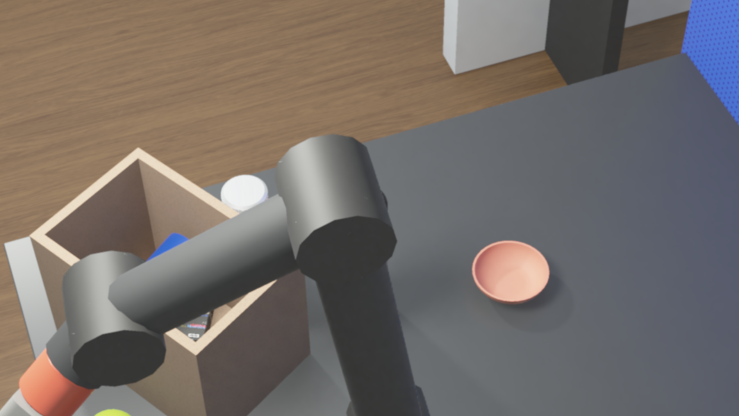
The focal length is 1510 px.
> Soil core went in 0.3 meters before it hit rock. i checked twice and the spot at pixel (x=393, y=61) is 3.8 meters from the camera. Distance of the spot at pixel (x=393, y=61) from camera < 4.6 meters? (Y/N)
Y
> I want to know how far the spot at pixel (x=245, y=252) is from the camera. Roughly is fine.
The camera is 1.5 meters from the spot at pixel (x=245, y=252).
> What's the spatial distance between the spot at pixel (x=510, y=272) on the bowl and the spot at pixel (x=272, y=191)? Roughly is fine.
I get 0.4 meters.
